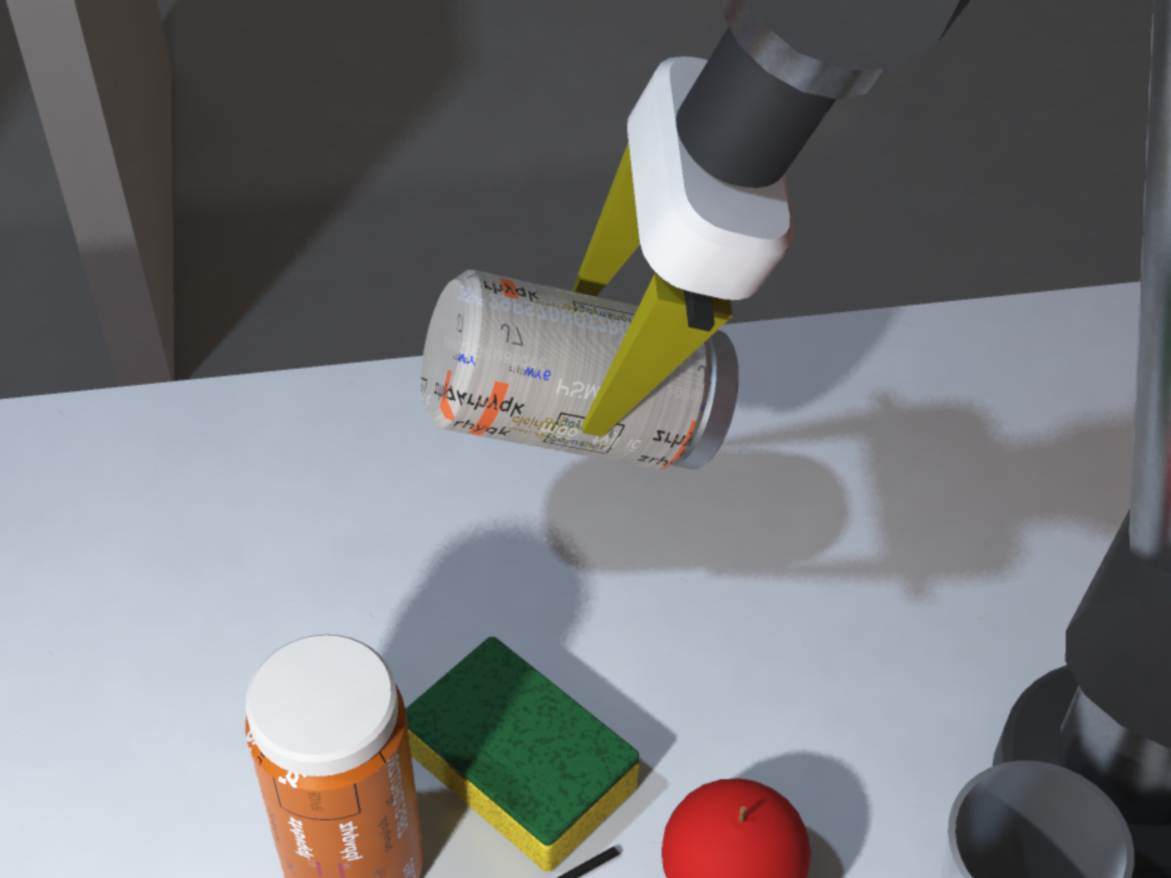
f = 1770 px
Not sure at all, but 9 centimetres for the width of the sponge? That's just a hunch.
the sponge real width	7 centimetres
